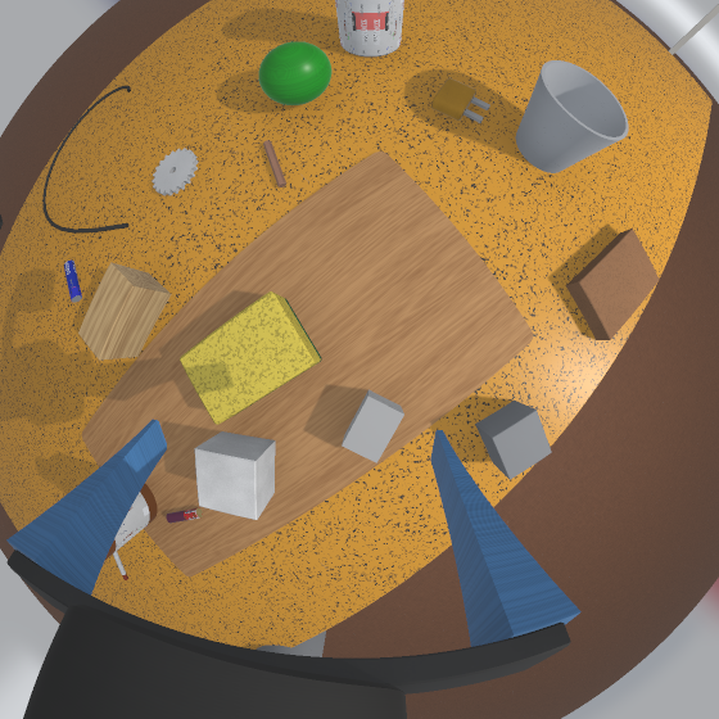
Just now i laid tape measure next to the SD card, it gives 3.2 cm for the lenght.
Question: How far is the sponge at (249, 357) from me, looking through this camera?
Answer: about 21 cm

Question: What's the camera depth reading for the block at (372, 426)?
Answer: about 21.8 cm

